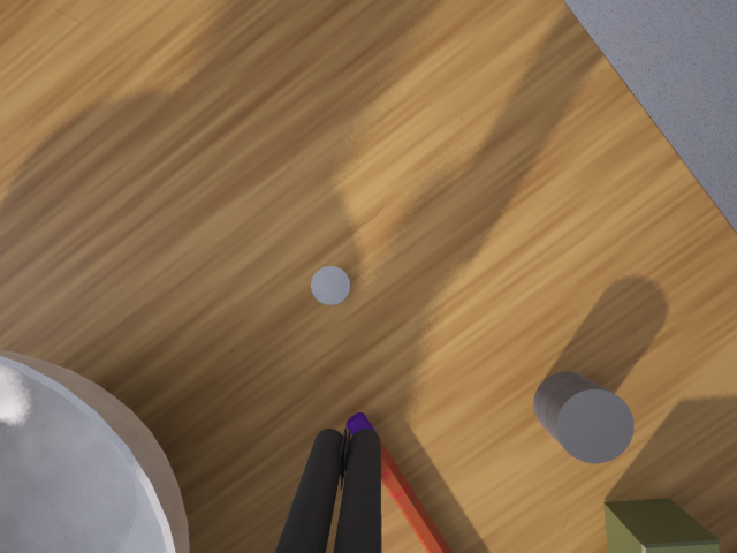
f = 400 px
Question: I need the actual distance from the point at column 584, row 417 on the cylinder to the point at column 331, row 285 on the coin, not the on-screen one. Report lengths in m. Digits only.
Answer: 0.122

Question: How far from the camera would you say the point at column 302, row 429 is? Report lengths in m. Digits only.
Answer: 0.195

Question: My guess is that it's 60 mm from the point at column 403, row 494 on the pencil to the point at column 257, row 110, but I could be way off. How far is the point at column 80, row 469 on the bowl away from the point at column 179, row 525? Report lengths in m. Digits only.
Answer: 0.089

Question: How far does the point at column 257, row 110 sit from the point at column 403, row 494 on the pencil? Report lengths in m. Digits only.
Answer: 0.193

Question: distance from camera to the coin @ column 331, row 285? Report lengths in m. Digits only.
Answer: 0.19

